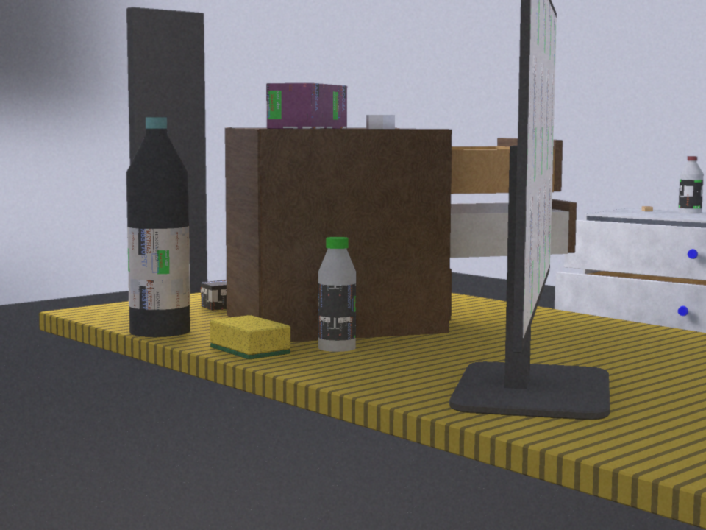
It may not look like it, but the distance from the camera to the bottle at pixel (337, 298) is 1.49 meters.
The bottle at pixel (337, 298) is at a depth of 1.49 meters.
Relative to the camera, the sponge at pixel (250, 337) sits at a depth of 1.44 meters.
